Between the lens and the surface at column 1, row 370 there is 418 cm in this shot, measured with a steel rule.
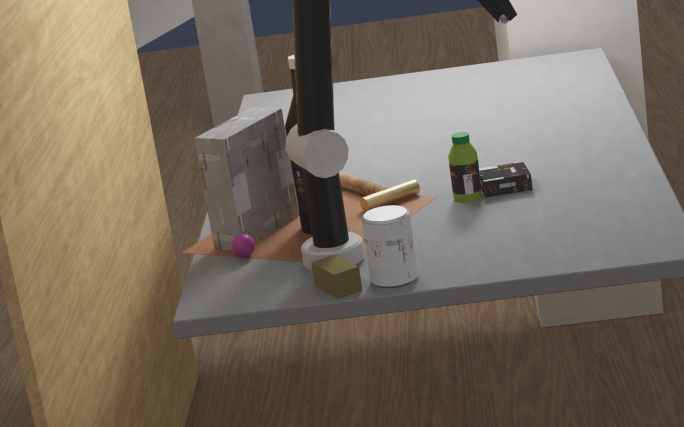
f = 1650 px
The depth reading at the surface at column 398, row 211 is 252 cm.
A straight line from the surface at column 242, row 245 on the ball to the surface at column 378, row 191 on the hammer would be 31 cm long.
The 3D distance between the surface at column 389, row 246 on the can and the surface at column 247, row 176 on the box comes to 37 cm.
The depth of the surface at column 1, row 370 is 418 cm.
